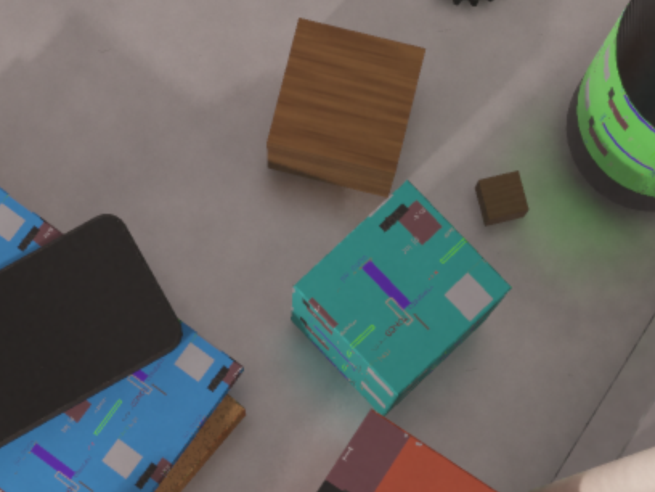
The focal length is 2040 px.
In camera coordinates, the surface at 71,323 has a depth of 97 cm.
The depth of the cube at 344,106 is 100 cm.
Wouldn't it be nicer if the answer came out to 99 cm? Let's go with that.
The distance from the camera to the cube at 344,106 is 100 cm.
